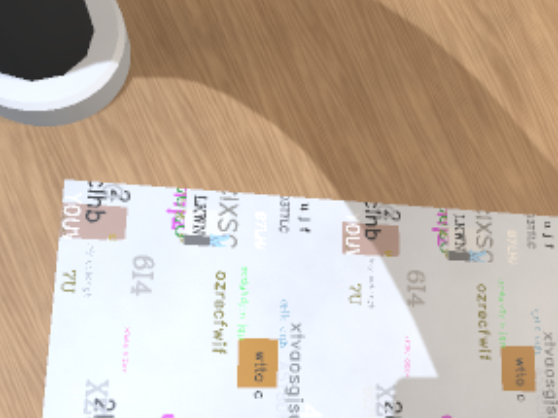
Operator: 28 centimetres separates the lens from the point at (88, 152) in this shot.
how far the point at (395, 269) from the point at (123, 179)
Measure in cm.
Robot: approx. 13.7 cm
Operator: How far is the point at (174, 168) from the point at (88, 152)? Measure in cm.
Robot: approx. 3.9 cm
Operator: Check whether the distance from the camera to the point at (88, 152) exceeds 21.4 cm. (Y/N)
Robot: Y
